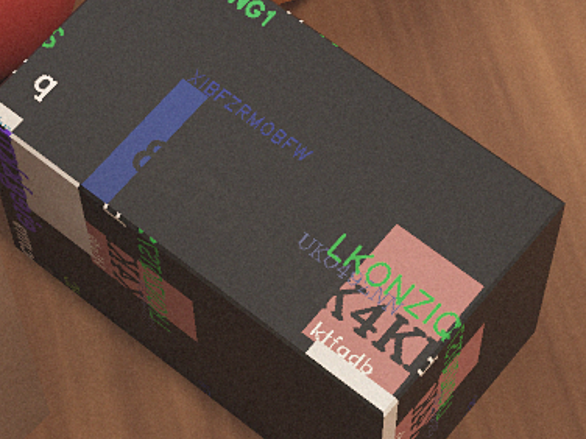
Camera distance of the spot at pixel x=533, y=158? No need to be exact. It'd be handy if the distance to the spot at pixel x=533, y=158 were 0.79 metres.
Depth: 0.57 metres.
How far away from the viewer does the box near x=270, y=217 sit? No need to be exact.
It's 0.48 metres away.
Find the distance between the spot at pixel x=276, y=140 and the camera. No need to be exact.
I'd estimate 0.49 metres.
